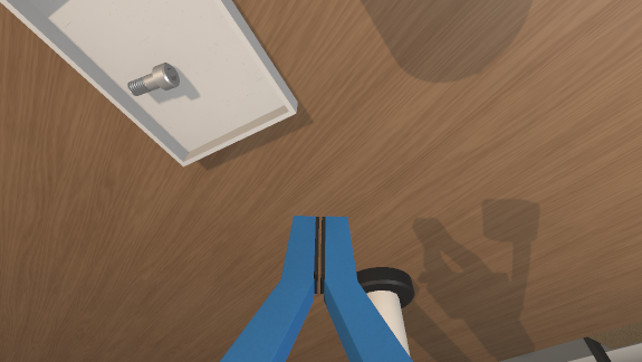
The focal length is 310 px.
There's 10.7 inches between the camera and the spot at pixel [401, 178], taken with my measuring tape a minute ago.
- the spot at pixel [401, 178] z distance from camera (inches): 10.7
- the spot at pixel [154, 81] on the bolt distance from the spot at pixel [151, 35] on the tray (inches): 1
